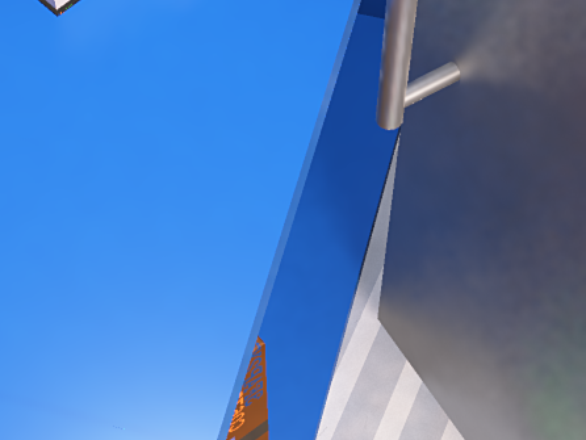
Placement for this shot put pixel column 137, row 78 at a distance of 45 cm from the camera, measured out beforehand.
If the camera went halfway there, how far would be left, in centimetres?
That would be 22.5 cm.

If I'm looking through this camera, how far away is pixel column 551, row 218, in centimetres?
The z-distance from the camera to pixel column 551, row 218 is 51.3 cm.

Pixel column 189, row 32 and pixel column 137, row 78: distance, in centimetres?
Pixel column 189, row 32 and pixel column 137, row 78 are 2.6 cm apart.

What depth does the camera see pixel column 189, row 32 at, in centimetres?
The distance between the lens and pixel column 189, row 32 is 46 cm.

